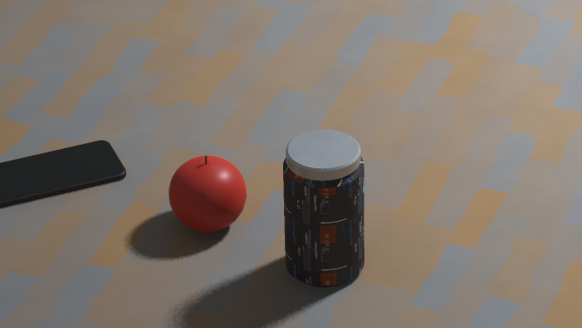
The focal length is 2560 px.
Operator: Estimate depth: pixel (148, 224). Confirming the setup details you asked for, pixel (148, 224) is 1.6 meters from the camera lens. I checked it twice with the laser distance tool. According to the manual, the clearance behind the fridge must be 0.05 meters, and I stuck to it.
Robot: 1.6 meters
